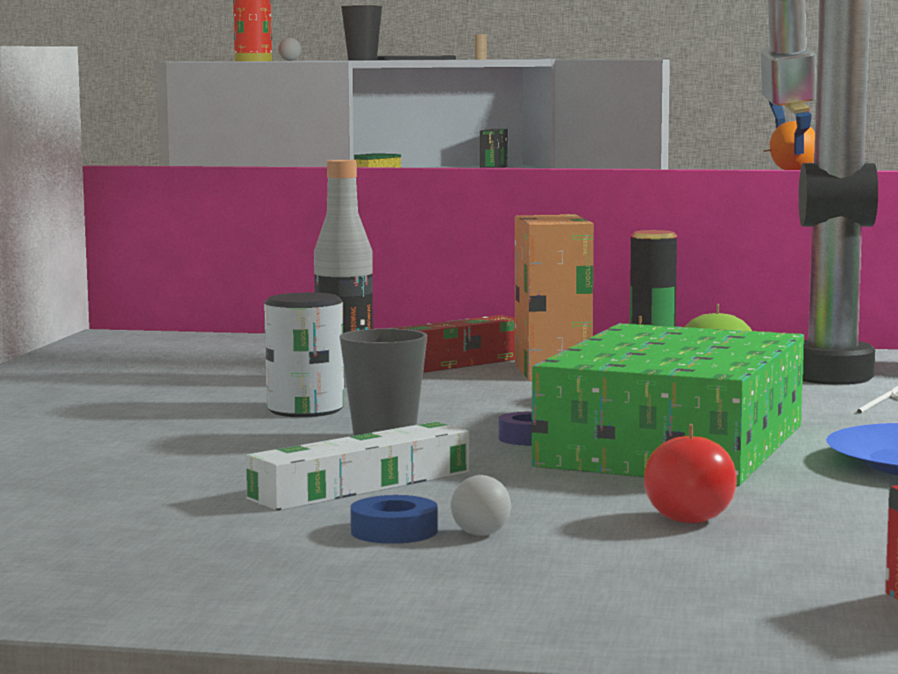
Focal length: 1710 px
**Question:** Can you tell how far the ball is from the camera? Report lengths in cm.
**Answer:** 120 cm

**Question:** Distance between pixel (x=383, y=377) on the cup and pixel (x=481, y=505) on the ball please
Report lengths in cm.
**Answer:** 30 cm

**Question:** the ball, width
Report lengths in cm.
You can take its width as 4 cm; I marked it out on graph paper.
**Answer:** 4 cm

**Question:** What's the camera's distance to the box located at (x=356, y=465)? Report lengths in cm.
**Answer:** 128 cm

